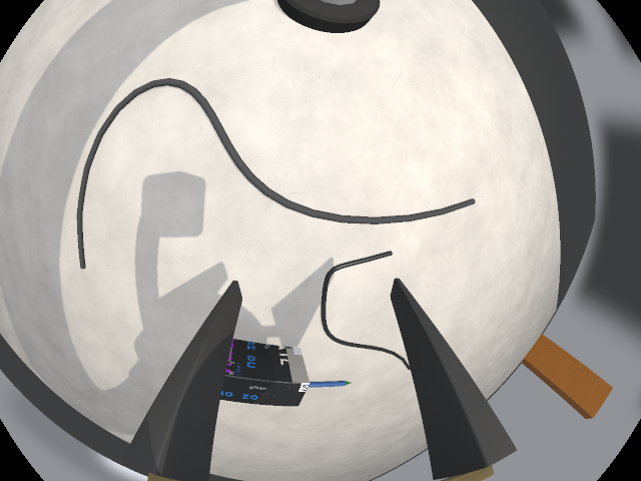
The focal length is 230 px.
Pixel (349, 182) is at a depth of 7 in.
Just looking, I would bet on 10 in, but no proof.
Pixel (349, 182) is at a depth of 7 in.
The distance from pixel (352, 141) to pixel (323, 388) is 11 in.
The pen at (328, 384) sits 9 in from the camera.
